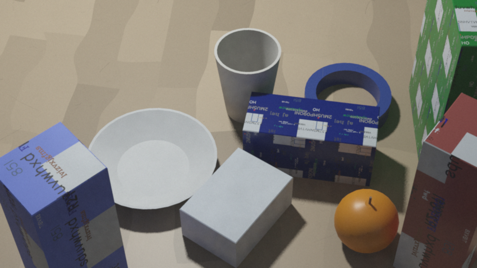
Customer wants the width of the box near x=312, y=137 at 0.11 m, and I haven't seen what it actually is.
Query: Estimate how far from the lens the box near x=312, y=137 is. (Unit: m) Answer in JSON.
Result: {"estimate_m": 0.876}
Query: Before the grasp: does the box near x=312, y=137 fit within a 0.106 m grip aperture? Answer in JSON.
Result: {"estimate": true}
